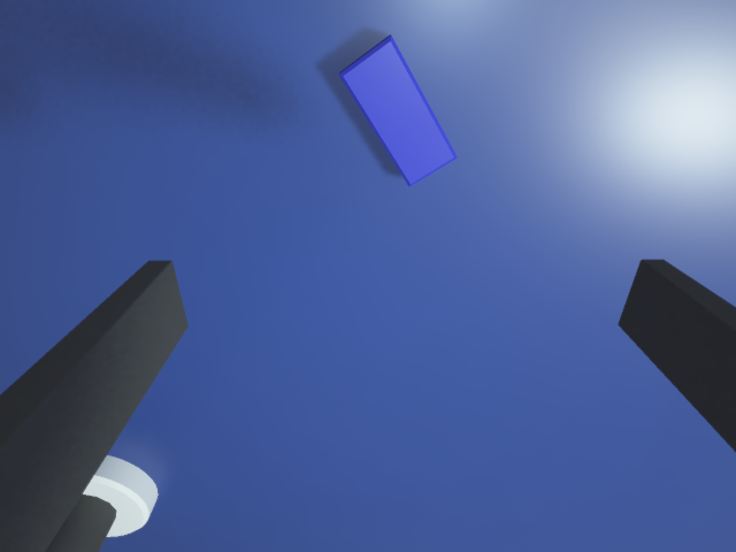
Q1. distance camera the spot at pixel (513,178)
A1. The range from the camera to the spot at pixel (513,178) is 8.2 inches.

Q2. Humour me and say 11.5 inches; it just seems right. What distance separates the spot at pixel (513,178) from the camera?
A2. The z-distance from the camera to the spot at pixel (513,178) is 8.2 inches.

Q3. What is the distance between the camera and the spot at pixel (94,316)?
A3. Measured from the camera, the spot at pixel (94,316) is 2.9 inches away.

